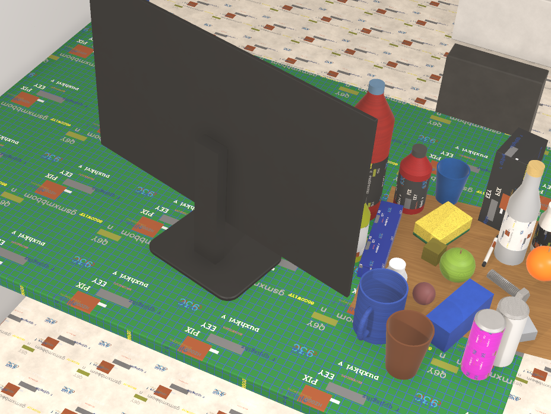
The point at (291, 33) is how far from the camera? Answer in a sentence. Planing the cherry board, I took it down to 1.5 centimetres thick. It's 369 centimetres away.
